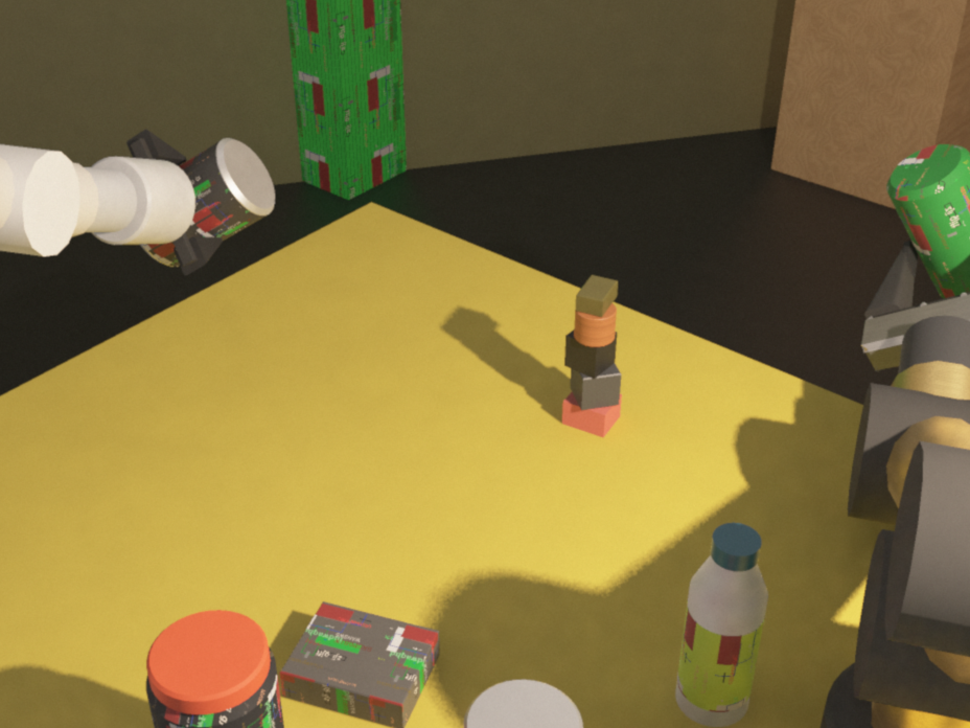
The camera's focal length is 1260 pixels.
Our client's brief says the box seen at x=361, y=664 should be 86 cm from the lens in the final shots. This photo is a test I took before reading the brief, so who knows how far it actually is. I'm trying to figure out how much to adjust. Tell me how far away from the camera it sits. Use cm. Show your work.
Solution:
Physical span ≈ 9.3 cm
Opposite edges: (295, 645), (425, 682)
Span in pixels = √((425 − 295)² + (682 − 645)²) = 135 px
Depth = focal length × physical span / span in pixels = 1260 × 9.3 / 135 = 86.8 cm
